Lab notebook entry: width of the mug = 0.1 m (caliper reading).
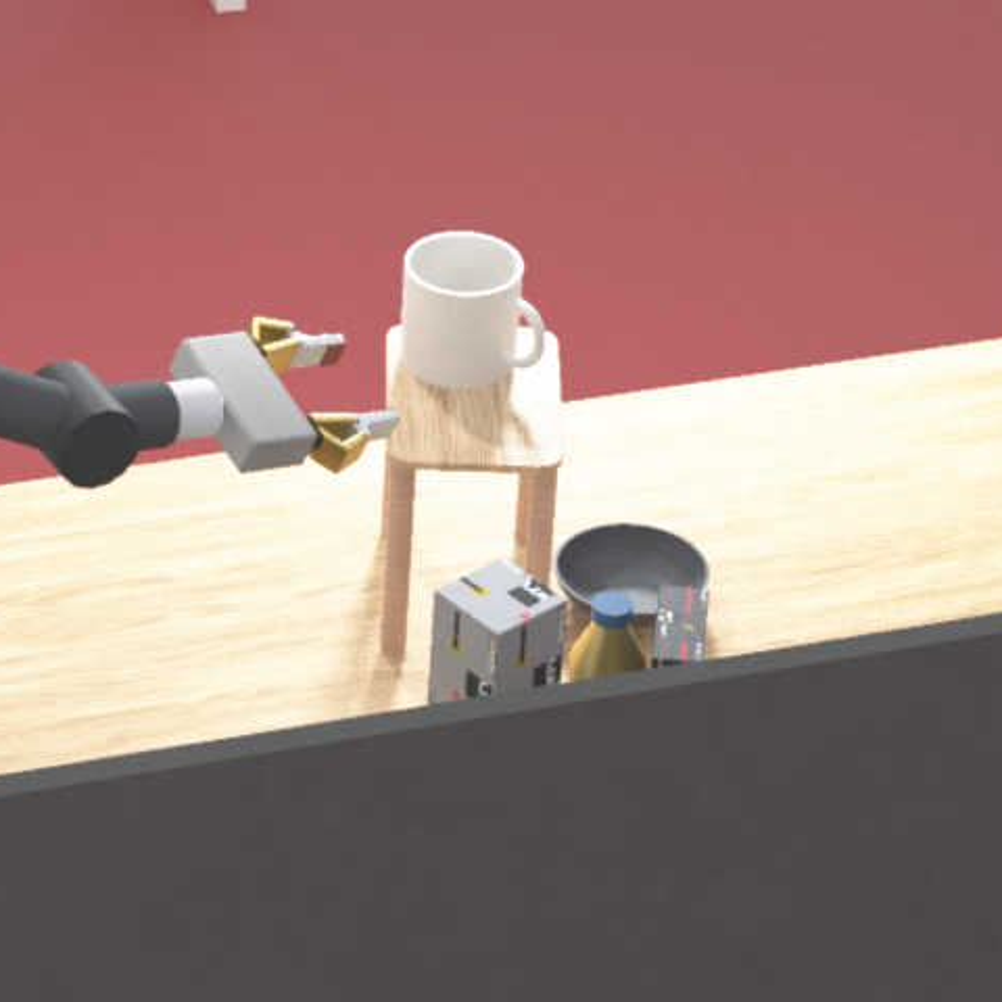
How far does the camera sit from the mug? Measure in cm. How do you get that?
Physical size ≈ 10.0 cm (your figure)
Edge pixels: (403, 309), (533, 309)
Size in pixels = 533 - 403 = 130 px
Focal length ≈ 4650 px
Distance = focal length · physical size / size in pixels = 4650 · 10.0 / 130 = 357.7 cm
